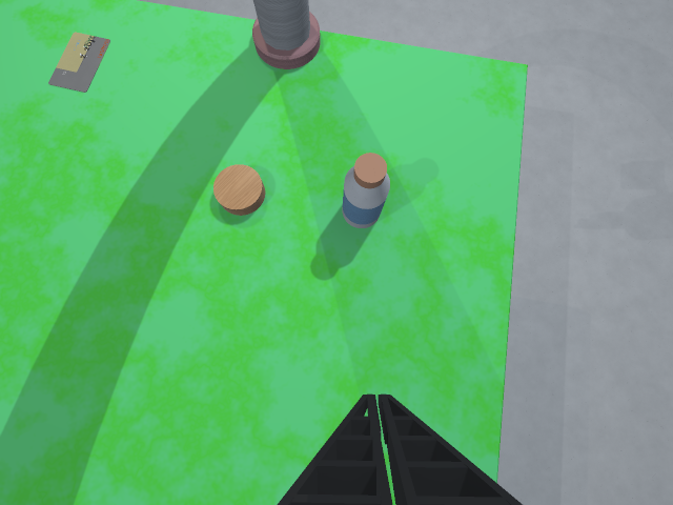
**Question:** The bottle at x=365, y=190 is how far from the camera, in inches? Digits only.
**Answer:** 13.3

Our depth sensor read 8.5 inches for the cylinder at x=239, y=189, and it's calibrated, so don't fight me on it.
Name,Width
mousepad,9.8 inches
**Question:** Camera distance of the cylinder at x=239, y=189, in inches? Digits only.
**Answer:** 8.5

